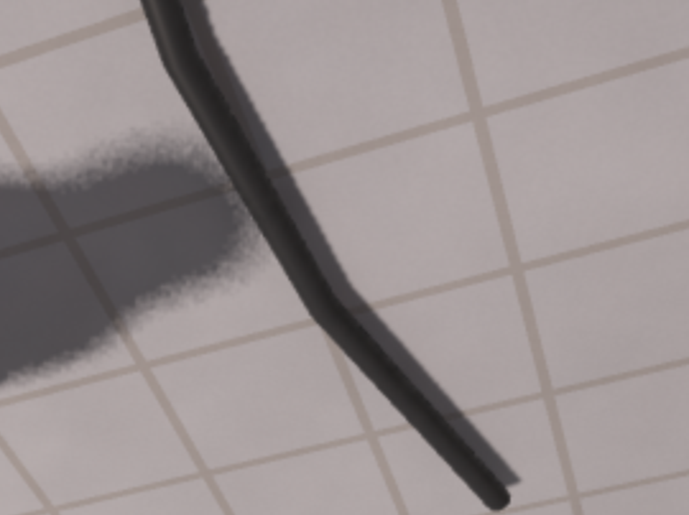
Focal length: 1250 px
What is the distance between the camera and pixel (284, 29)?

About 7.2 inches.

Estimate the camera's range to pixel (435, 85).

About 7.6 inches.

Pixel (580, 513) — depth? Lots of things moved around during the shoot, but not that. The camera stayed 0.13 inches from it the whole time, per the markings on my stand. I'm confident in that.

Roughly 10.6 inches. The 0.13 inches figure must have the wrong number or unit.

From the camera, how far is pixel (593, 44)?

About 7.5 inches.

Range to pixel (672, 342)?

About 9.3 inches.

